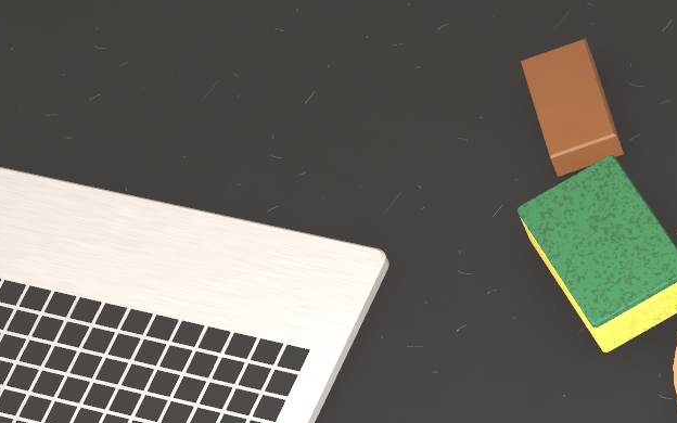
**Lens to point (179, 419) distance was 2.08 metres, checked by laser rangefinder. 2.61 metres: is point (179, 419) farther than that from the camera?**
no

